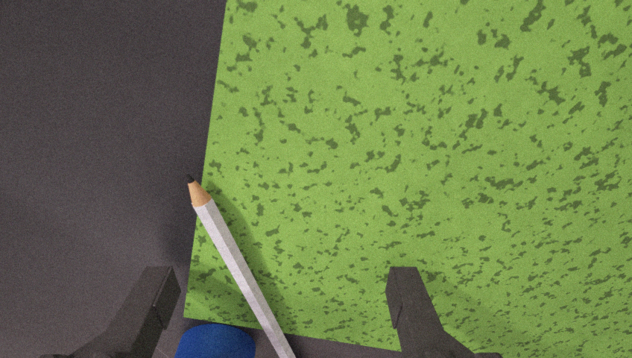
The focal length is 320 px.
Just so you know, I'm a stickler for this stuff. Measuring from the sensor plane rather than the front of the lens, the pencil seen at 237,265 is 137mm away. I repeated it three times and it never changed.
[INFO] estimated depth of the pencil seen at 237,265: 137mm.
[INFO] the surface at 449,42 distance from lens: 98mm.
